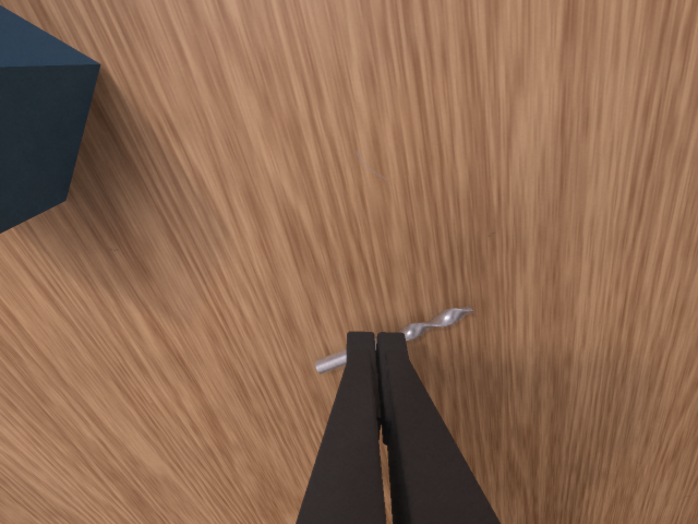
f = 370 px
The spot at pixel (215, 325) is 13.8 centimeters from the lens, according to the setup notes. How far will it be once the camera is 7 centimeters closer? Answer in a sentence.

Going by the figure you gave, it's 6.8 centimeters.

